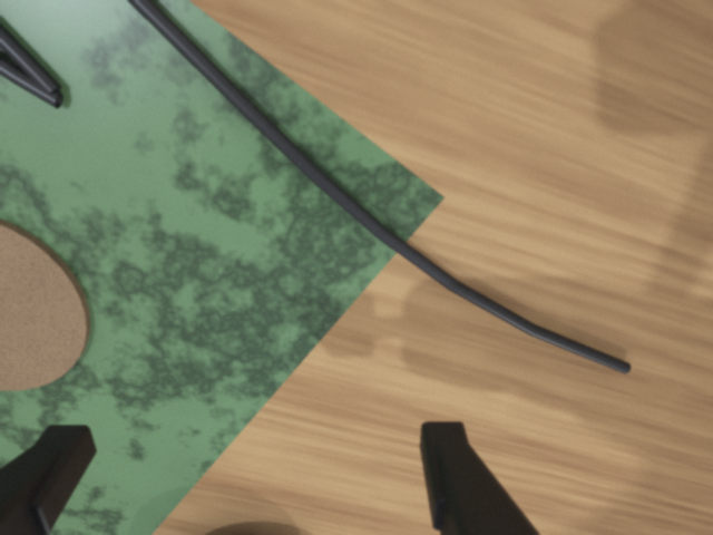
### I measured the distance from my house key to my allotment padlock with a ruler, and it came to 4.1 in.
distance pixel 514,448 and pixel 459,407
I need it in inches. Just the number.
1.7

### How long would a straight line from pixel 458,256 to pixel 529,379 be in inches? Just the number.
3.1

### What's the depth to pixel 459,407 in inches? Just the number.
9.9

